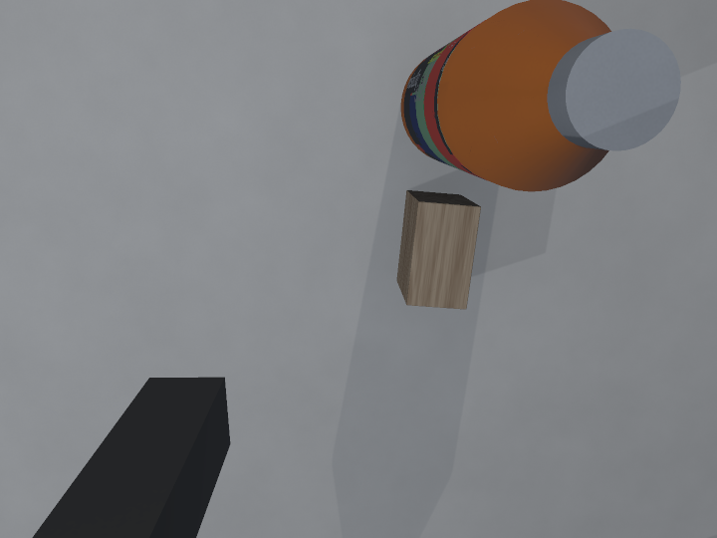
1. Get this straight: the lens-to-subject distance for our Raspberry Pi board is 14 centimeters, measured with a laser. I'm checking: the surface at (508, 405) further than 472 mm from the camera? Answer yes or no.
No
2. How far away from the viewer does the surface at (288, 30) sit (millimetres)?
333 mm
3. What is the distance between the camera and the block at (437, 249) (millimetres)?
316 mm
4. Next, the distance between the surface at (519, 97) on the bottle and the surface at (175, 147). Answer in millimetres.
231 mm
